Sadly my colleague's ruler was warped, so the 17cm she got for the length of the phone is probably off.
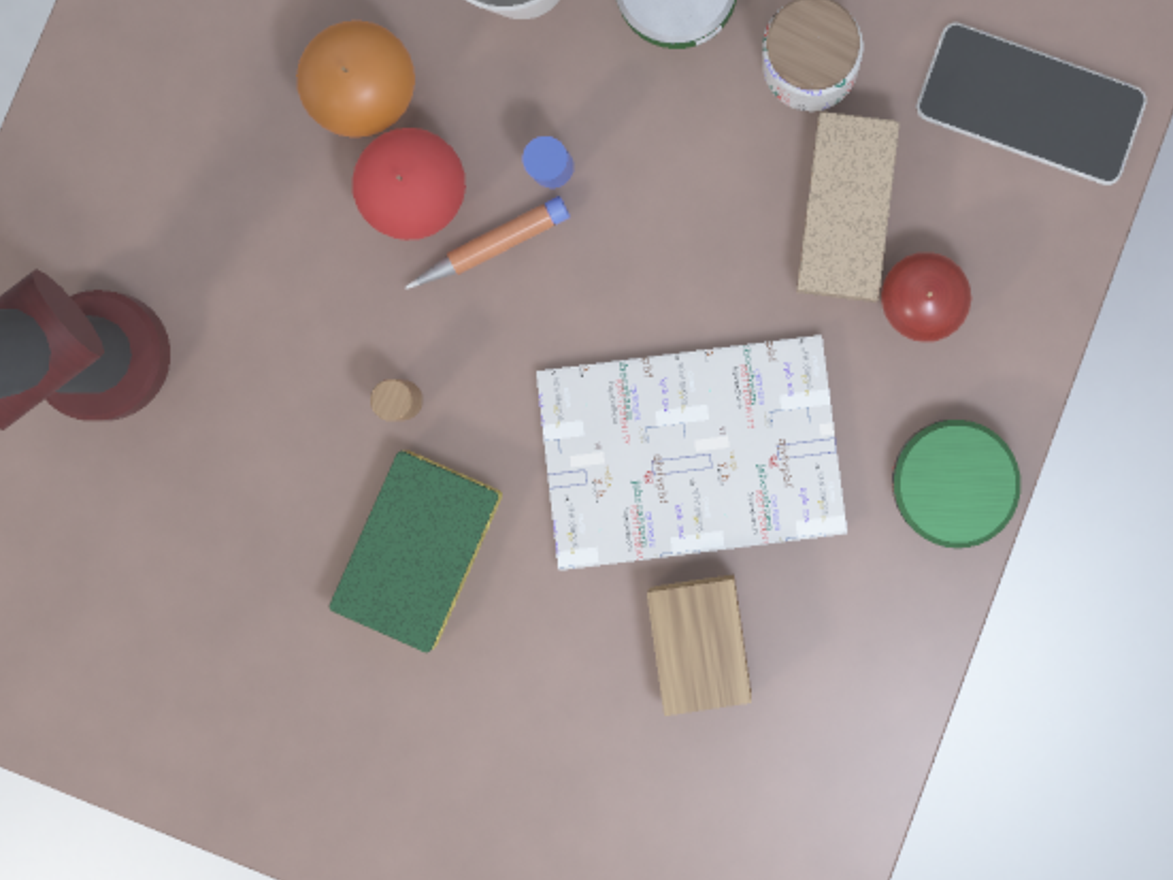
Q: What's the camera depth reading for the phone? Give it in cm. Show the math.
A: Real span ≈ 14.7 cm
Endpoints: (931, 67), (1131, 140)
Apparent span = √((1131 - 931)² + (140 - 67)²) = 213 px
Focal length ≈ 2260 px
Depth = focal length · real span / apparent span = 2260 · 14.7 / 213 = 156.0 cm
